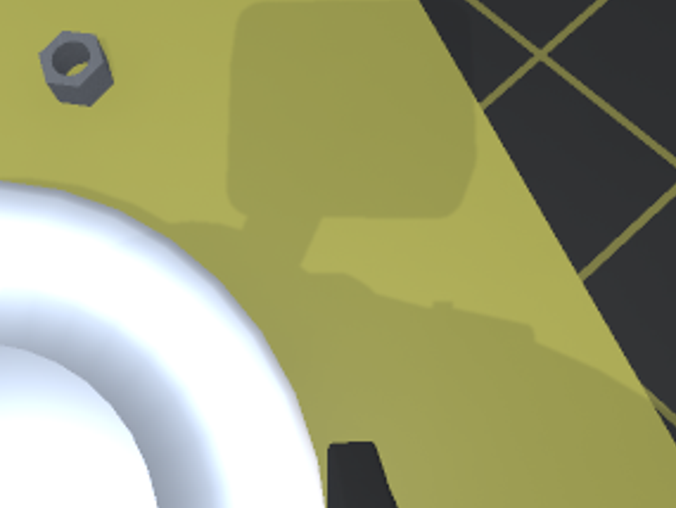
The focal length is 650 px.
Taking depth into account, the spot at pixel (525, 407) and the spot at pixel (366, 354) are 4.6 cm apart.
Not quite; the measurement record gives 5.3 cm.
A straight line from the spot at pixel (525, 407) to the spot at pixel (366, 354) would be 5.3 cm long.
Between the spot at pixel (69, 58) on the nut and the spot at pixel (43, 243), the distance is 8.2 cm.
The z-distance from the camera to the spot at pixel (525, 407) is 20.6 cm.
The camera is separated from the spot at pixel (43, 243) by 21.3 cm.
